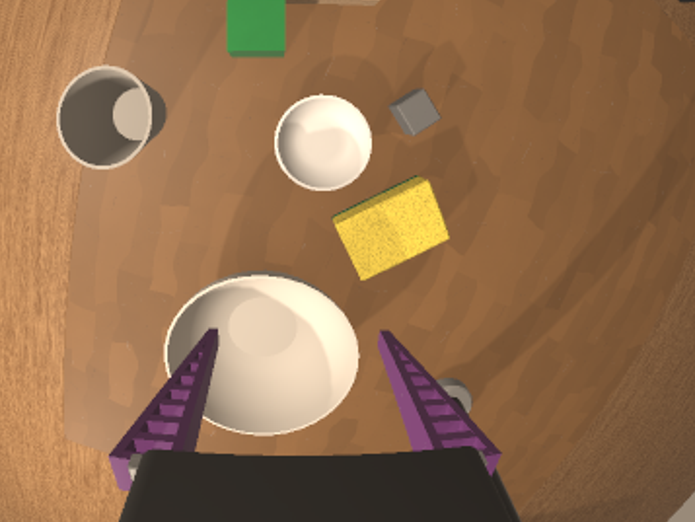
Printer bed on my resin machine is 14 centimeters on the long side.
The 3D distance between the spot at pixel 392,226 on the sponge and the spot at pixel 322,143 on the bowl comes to 10.9 centimeters.
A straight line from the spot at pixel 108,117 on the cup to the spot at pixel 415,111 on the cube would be 30.2 centimeters long.
